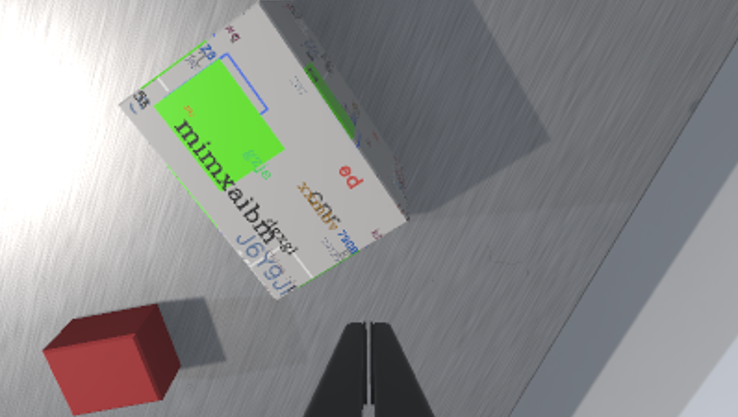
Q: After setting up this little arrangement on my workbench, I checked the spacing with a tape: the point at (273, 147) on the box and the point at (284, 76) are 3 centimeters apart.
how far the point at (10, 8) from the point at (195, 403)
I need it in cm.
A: 26.4cm
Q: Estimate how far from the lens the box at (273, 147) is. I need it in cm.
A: 25.5cm
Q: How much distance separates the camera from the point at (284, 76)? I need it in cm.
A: 24.5cm
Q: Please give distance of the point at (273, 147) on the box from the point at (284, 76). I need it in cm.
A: 3cm
